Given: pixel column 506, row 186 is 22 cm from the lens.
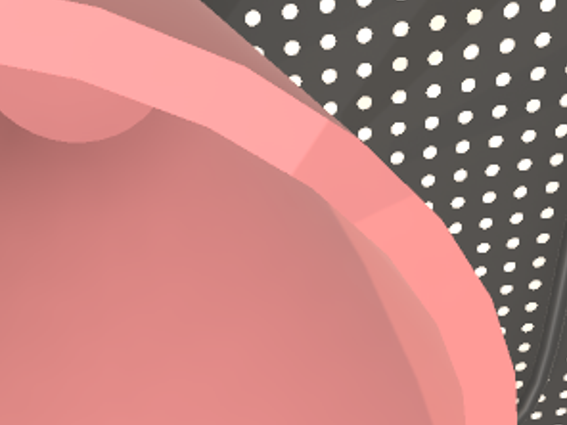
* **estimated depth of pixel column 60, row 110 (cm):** 16.4
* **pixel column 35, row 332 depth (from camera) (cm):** 11.5
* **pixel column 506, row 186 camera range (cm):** 22
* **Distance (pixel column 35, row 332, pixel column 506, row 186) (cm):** 16.2
